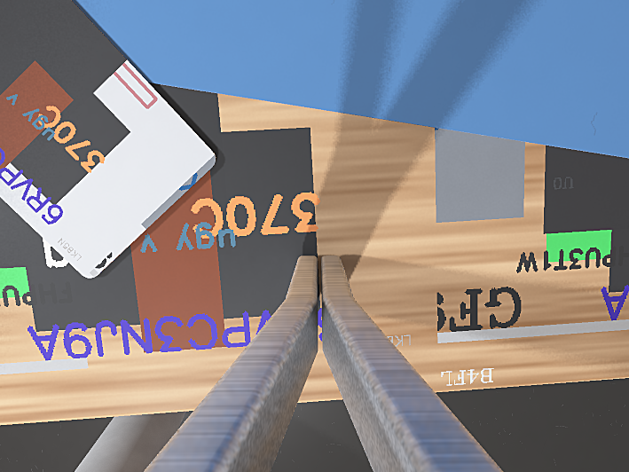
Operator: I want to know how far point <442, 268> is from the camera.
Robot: about 13.7 centimetres
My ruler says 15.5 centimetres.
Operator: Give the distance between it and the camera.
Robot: 15.5 centimetres
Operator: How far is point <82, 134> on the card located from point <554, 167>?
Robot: about 15.8 centimetres
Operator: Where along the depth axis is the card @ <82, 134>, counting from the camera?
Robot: about 14.1 centimetres
